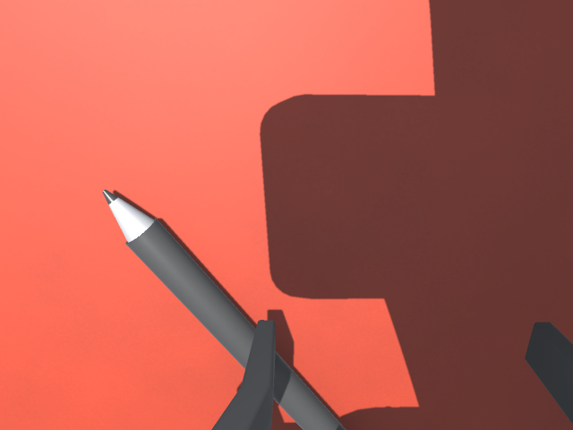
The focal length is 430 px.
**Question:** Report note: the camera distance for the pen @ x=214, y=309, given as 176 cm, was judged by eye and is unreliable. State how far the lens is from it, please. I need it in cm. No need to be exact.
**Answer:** 11 cm

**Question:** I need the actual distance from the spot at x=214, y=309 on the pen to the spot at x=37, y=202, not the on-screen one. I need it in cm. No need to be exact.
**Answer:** 5 cm

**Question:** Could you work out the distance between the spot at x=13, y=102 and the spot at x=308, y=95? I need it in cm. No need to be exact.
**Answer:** 7 cm

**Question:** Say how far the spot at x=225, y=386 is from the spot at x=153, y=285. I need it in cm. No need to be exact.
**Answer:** 4 cm

